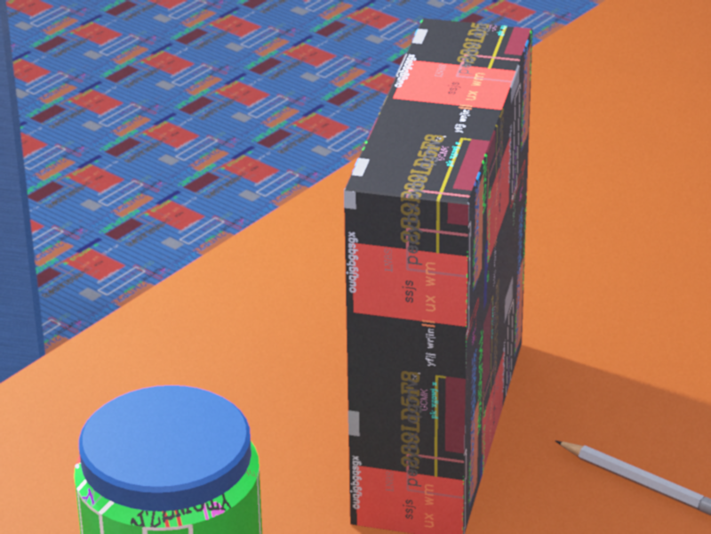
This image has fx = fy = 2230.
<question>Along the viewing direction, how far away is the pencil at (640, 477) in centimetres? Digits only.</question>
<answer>120.3</answer>
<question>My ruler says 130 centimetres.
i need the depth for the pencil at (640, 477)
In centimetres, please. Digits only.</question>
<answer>130</answer>
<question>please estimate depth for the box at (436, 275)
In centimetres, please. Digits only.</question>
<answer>116.9</answer>
